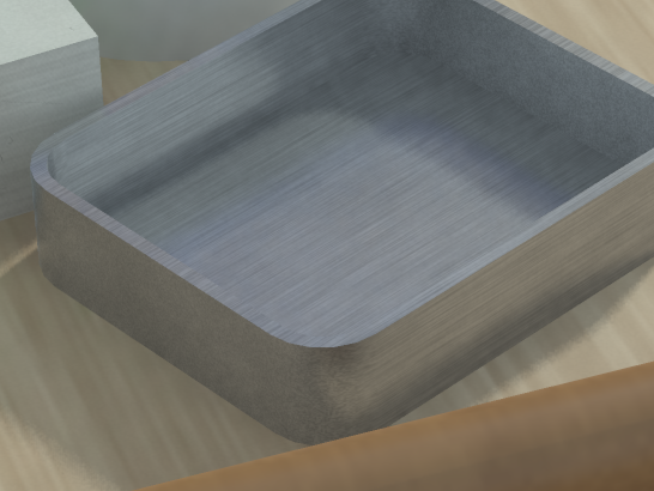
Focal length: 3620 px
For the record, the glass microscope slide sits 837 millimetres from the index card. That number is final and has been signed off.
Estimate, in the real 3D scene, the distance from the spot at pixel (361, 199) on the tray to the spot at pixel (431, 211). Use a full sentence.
Going straight from the spot at pixel (361, 199) on the tray to the spot at pixel (431, 211) covers 16 millimetres.
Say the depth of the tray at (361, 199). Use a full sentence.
Measured from the camera, the tray at (361, 199) is 781 millimetres away.
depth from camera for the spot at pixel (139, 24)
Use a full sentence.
The camera is separated from the spot at pixel (139, 24) by 825 millimetres.
